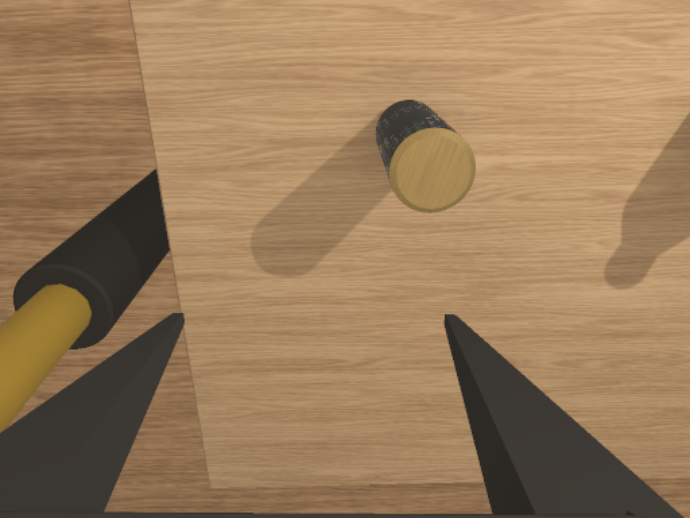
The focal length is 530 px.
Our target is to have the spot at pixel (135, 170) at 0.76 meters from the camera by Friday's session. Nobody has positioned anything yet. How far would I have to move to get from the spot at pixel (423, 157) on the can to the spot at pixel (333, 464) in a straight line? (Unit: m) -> 0.405
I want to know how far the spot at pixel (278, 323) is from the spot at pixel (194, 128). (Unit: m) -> 0.196
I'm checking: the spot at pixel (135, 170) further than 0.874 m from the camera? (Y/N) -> Y
